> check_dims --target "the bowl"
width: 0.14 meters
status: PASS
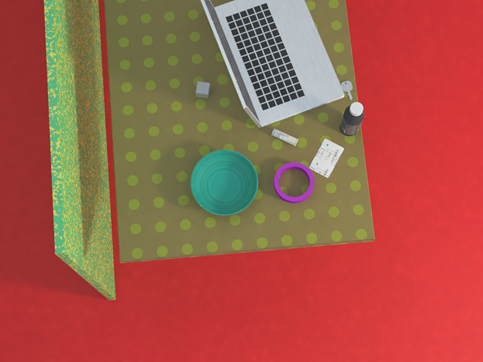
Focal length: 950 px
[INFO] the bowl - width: 0.14 meters.
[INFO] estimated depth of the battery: 2.02 meters.
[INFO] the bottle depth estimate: 1.93 meters.
